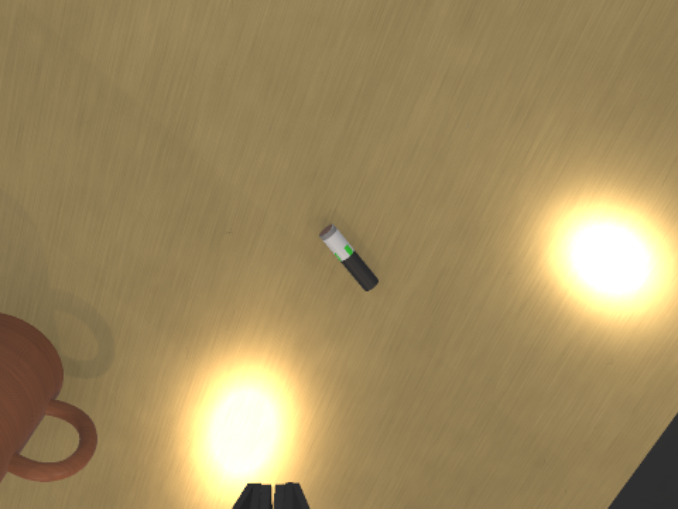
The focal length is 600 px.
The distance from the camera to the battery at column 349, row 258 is 34 centimetres.
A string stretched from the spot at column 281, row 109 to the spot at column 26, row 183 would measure 15 centimetres.
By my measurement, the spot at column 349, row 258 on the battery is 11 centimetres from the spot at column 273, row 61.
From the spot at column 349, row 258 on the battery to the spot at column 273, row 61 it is 11 centimetres.
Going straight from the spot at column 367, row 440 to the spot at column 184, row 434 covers 12 centimetres.
